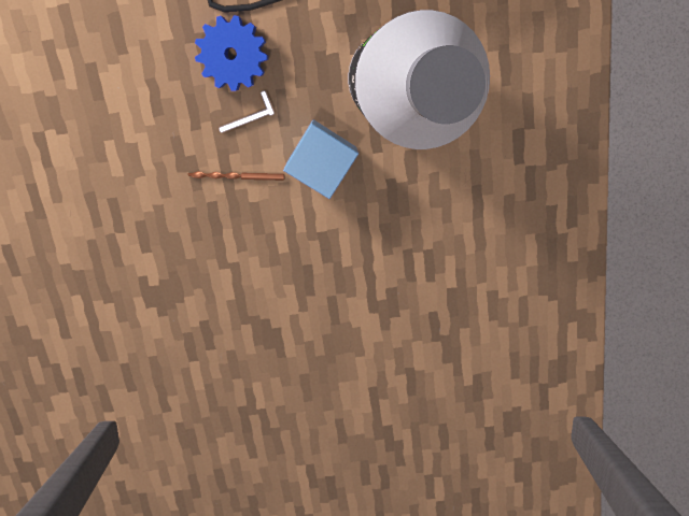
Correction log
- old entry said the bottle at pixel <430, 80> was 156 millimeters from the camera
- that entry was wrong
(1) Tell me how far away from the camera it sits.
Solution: Depth: 227 millimeters.
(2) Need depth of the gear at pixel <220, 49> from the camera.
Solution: It's about 393 millimeters away.
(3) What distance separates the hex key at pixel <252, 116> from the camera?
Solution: The hex key at pixel <252, 116> sits about 417 millimeters away.
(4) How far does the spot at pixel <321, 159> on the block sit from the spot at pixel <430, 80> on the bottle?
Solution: I get 176 millimeters.
